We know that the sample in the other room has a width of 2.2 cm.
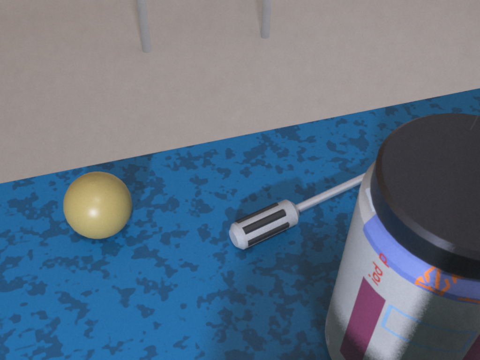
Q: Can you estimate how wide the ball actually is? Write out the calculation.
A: Distance ≈ 34.3 cm
Edge pixels: (63, 205), (131, 205)
Size in pixels = 131 − 63 = 68 px
Focal length ≈ 590 px
Real size = distance × size in pixels / focal length = 34.3 × 68 / 590 = 4.0 cm
